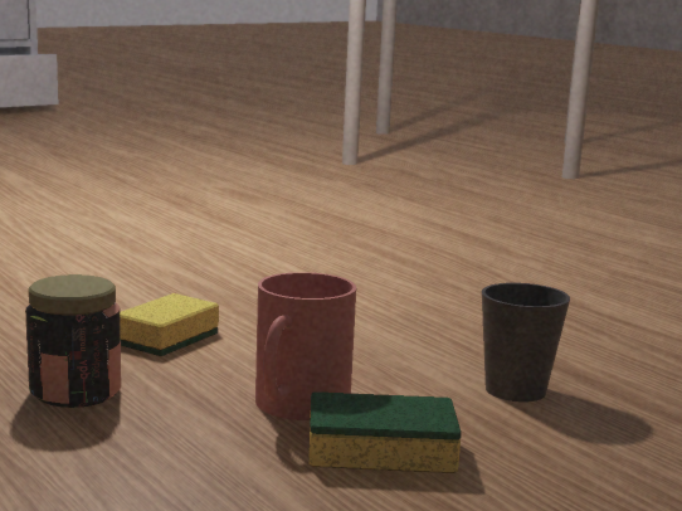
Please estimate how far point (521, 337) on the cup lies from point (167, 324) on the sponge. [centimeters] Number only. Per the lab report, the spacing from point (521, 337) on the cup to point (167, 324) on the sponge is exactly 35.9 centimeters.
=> 35.9
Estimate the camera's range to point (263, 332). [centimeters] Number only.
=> 103.1
